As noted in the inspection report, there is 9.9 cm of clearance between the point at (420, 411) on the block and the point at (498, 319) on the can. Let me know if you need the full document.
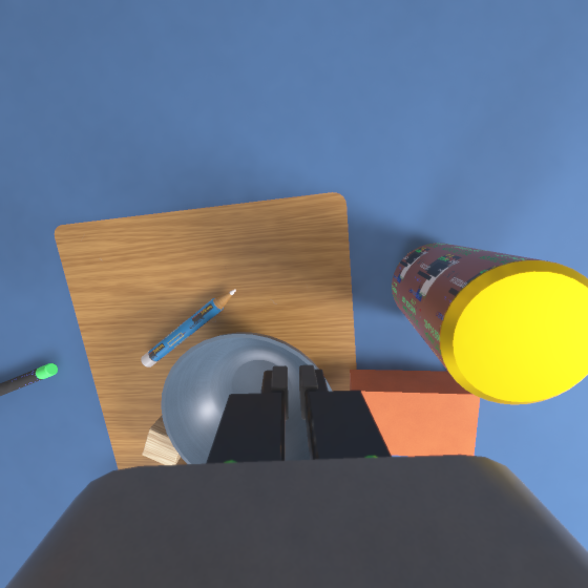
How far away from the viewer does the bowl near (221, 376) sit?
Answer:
20.7 cm.
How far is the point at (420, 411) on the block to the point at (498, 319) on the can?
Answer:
9.9 cm.
